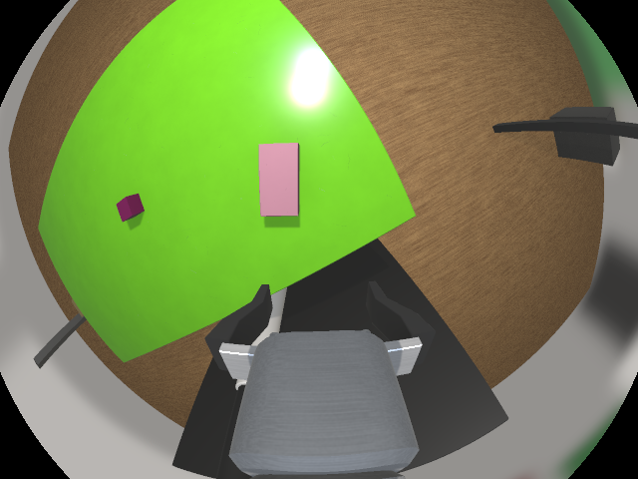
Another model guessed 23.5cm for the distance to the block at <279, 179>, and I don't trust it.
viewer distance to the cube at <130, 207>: 26.3cm
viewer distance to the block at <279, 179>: 26.2cm
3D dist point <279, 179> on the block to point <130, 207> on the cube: 27.2cm
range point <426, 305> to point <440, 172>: 94.1cm
